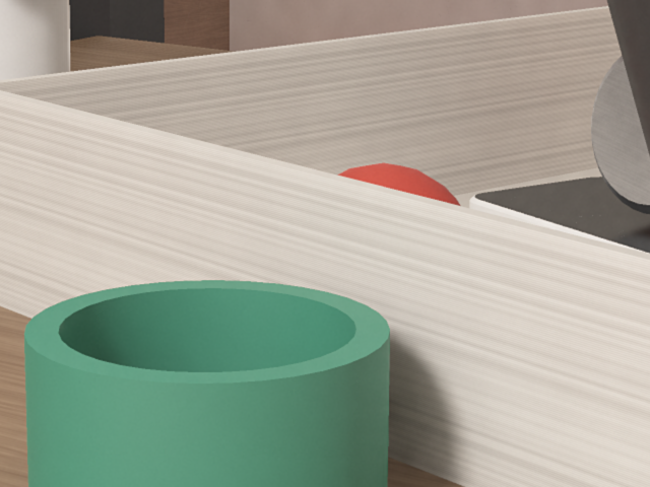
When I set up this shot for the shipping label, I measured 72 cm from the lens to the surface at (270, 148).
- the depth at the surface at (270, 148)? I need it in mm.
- 720 mm
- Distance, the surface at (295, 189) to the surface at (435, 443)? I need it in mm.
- 74 mm
